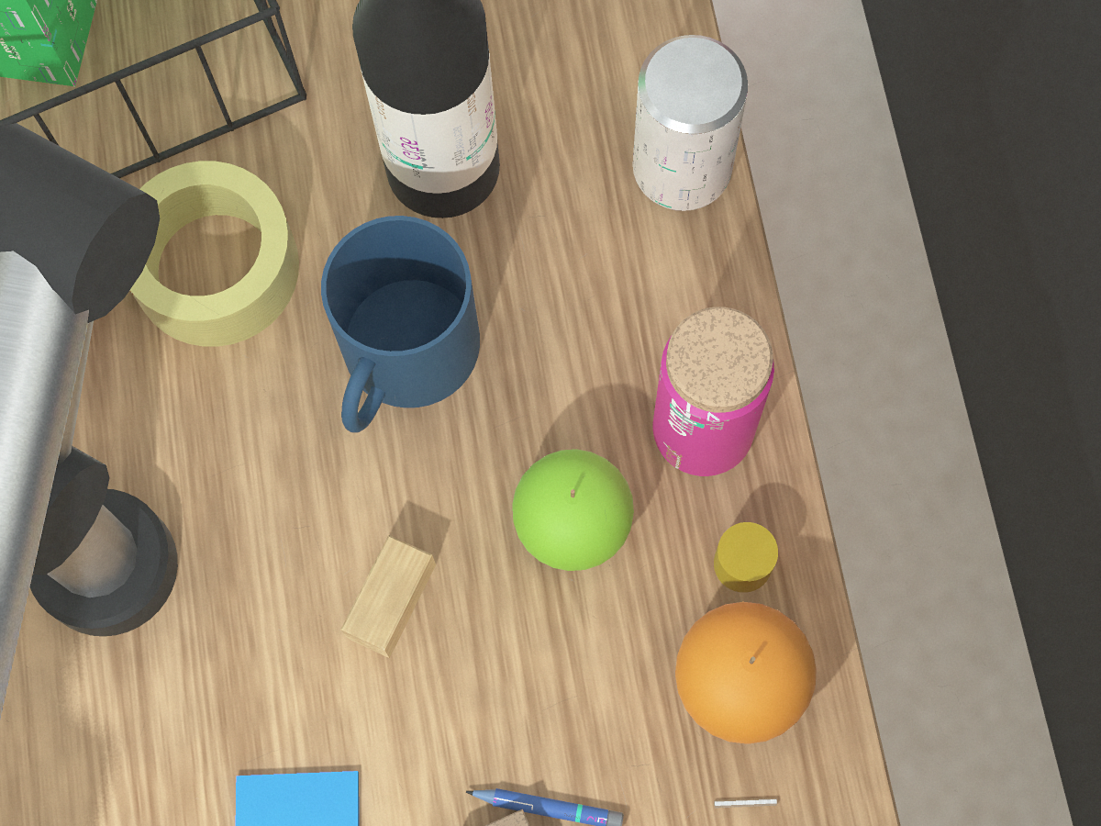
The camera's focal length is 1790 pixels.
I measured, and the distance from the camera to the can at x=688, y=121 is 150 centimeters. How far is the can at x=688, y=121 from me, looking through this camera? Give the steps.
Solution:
Distance from the camera: about 150.0 cm (given)
No estimate is needed, so the answer is 150.0 cm.
